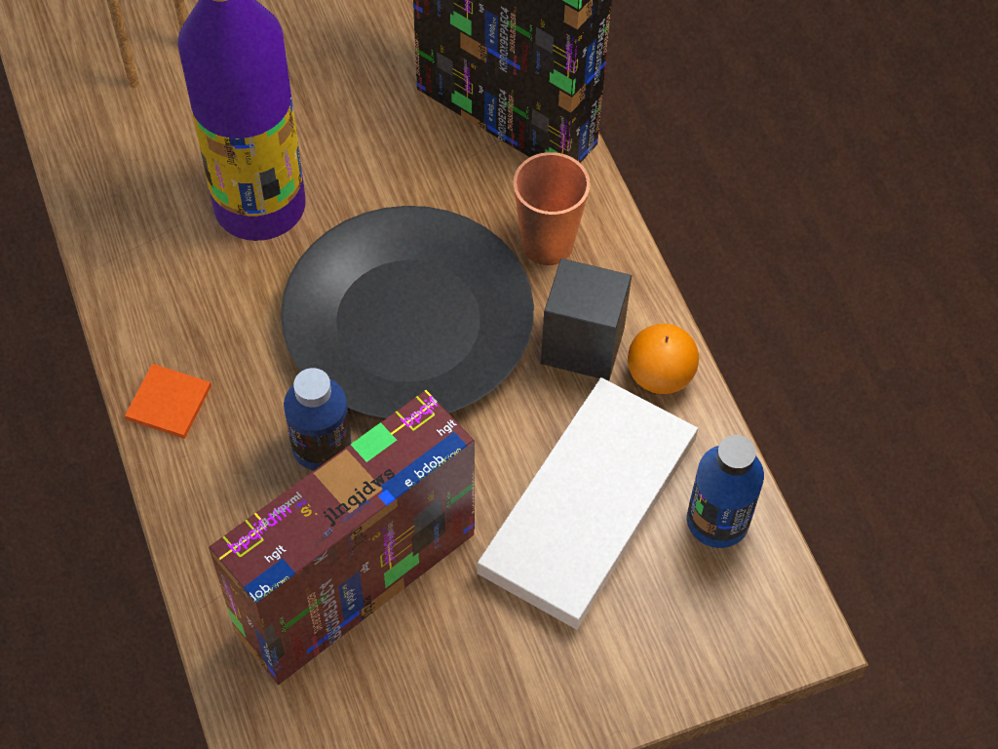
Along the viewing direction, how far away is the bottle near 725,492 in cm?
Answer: ~142cm
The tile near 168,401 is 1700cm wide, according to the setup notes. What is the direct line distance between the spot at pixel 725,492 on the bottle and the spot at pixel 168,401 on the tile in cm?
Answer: ~50cm
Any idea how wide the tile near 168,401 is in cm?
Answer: About 6cm, going by the photo. Is 1700cm a typo?
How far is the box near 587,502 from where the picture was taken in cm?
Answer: ~150cm
